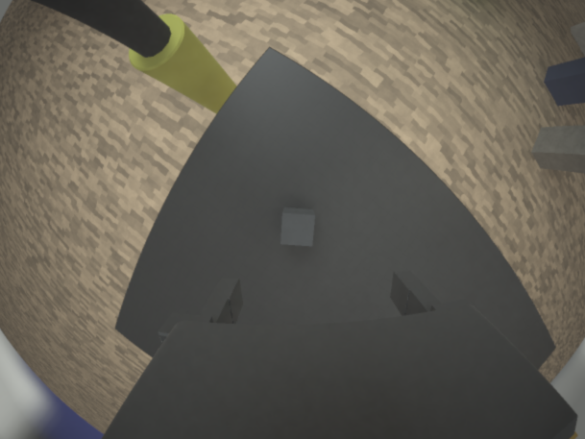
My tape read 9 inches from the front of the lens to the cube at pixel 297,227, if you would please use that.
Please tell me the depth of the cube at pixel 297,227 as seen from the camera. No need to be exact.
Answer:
It's 9 inches away.
